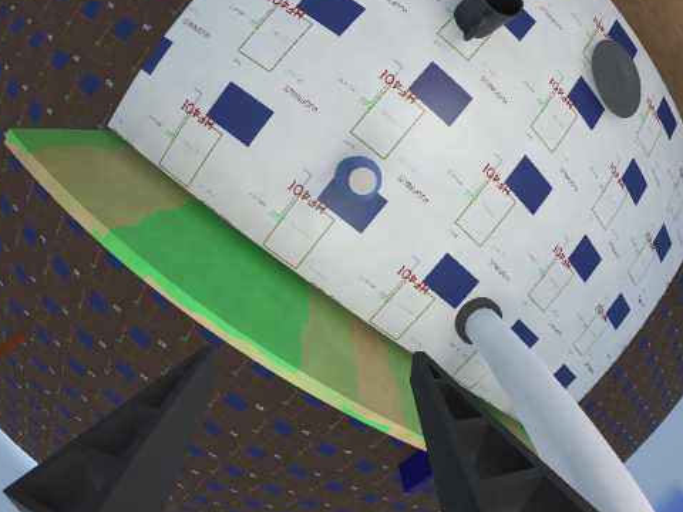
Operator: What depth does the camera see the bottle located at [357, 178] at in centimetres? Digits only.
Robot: 34.8
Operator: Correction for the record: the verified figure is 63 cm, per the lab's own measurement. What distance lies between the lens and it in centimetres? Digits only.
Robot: 63
